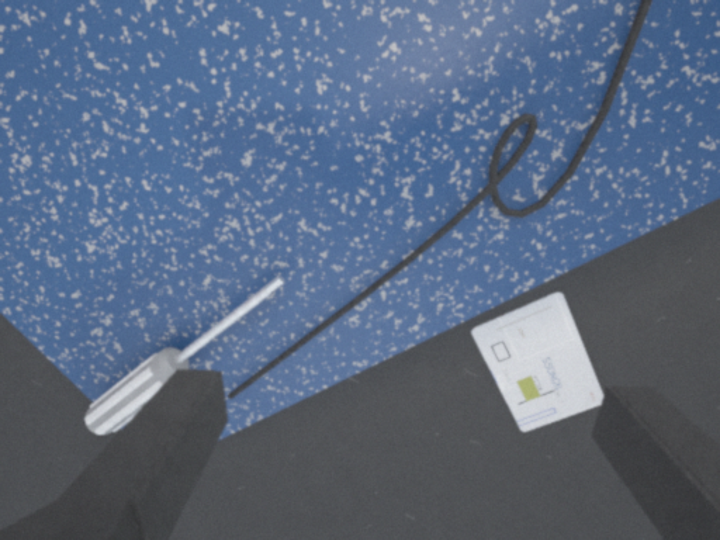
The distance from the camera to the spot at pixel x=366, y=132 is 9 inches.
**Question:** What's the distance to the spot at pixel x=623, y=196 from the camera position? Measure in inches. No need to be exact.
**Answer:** The depth is 9 inches.

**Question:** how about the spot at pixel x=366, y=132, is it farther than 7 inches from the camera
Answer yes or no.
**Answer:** yes

